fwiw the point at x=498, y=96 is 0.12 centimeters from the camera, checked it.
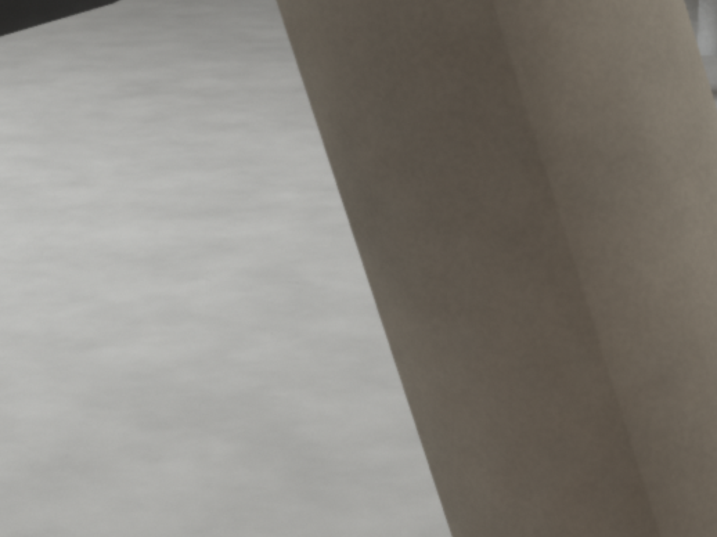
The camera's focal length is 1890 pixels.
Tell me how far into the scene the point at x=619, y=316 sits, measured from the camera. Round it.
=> About 26 centimeters
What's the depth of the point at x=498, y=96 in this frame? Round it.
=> I think there's been a mix-up: it looks like 26 centimeters, not 0.12 centimeters.
